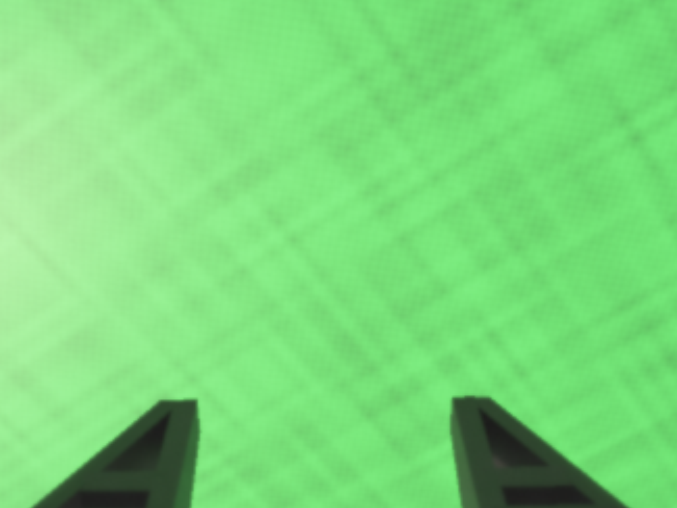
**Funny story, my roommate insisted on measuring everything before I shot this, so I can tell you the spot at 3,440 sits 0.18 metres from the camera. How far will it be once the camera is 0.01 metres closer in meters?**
That would be 0.17 metres.

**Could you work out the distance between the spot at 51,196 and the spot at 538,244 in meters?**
0.08 metres

